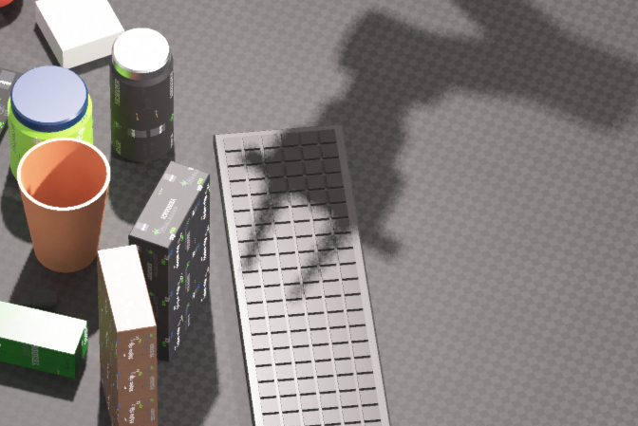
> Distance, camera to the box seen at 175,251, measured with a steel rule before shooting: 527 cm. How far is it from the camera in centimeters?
527
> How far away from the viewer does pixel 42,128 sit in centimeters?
545
